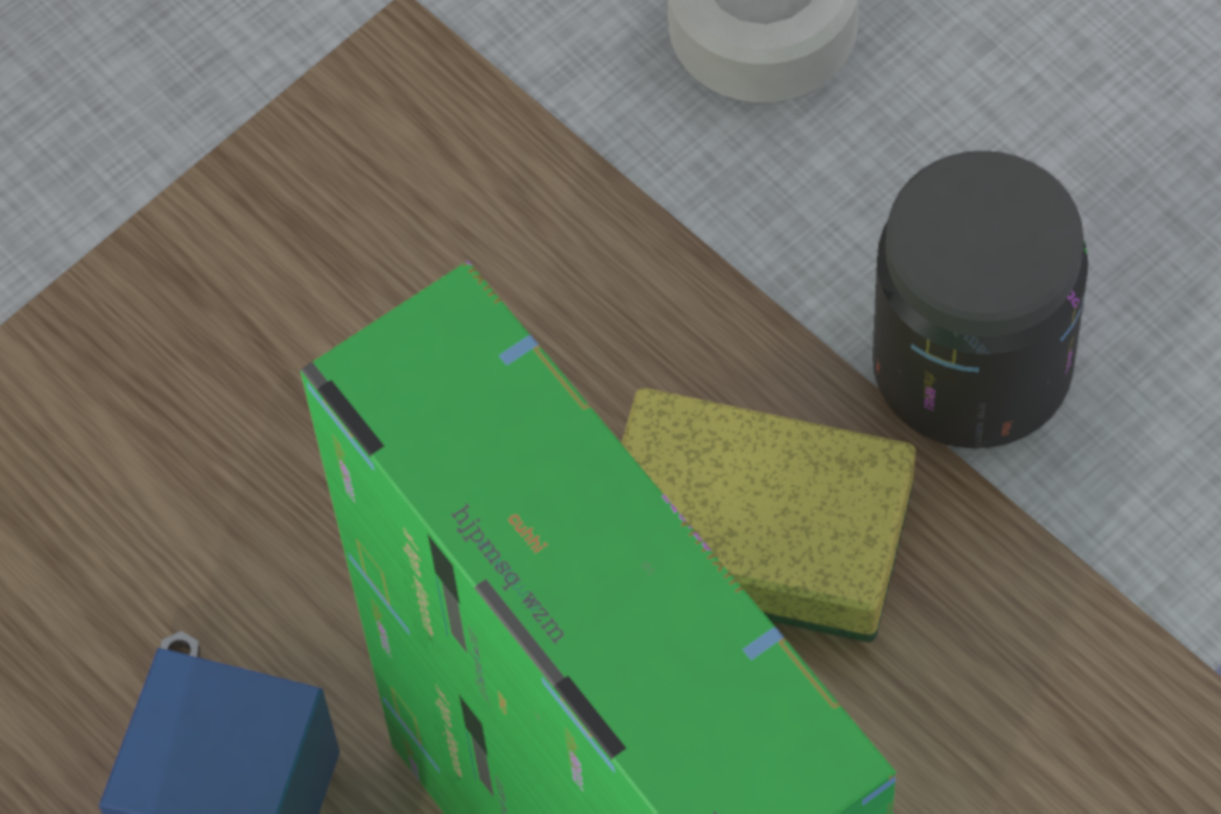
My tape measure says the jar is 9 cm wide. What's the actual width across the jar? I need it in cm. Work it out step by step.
True size ≈ 9.0 cm (your figure)
Answer: 9.0 cm
